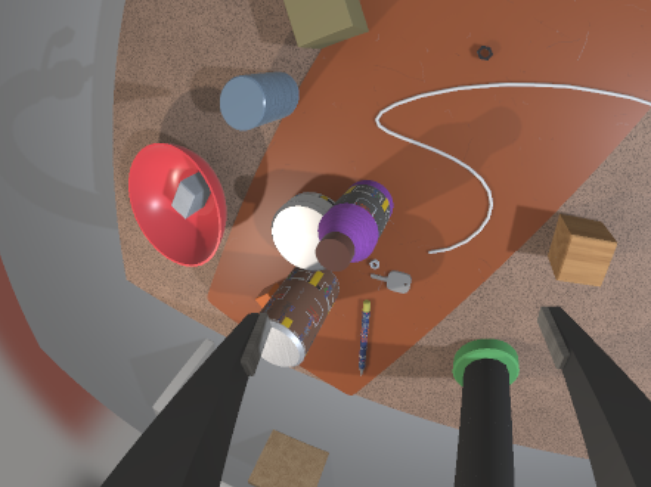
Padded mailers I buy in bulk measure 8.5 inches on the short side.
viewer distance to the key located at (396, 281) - 15.8 inches.
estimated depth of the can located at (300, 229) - 14.9 inches.
